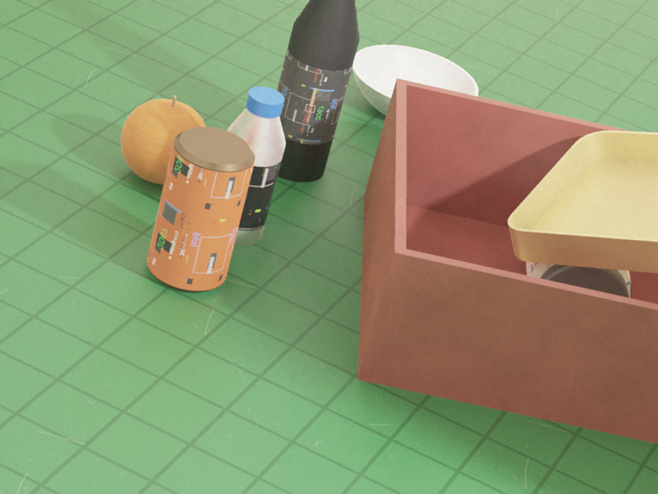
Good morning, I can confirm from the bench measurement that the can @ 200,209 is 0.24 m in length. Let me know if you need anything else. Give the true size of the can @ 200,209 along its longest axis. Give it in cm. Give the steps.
Actual size = 24.0 cm (as stated)
So the length is 24.0 cm.
